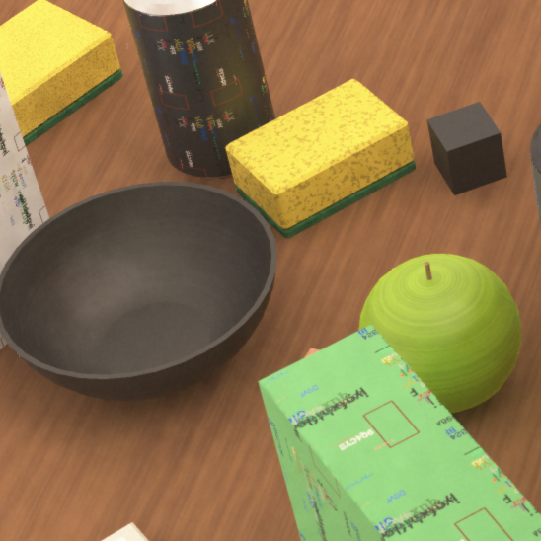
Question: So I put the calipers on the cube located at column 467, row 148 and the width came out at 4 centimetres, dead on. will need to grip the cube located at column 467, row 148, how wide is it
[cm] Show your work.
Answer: Actual span = 4.0 cm (given)
So the width is 4.0 cm.
